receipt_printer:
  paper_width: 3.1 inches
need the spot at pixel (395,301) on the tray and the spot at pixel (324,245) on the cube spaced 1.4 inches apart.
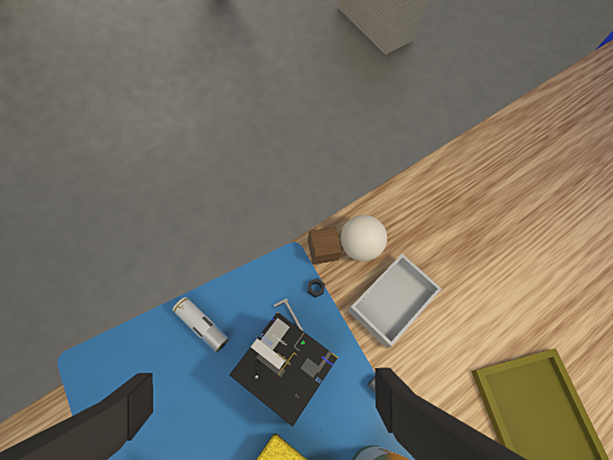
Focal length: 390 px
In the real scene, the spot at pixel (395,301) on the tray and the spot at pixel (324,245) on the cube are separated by 4.4 inches, point to point.
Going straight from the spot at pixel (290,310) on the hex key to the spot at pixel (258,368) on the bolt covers 3.7 inches.
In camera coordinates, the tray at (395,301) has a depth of 18.6 inches.
